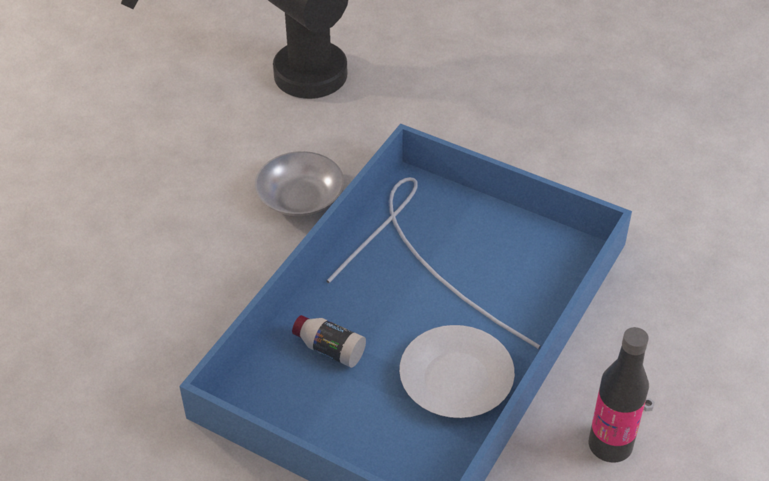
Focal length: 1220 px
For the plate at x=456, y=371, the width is 0.16 m.
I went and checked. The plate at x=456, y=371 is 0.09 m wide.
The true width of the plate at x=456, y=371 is 0.09 m.
